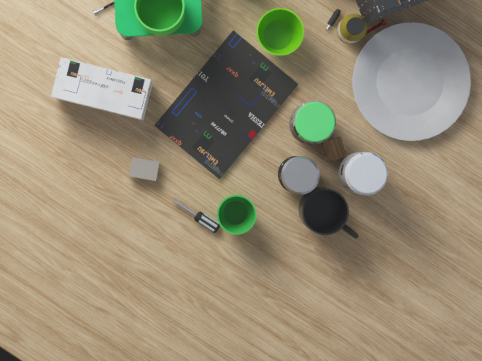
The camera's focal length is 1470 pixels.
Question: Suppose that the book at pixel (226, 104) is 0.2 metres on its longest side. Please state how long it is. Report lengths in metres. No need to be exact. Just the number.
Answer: 0.2

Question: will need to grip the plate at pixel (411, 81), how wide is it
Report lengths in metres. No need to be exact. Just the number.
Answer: 0.2

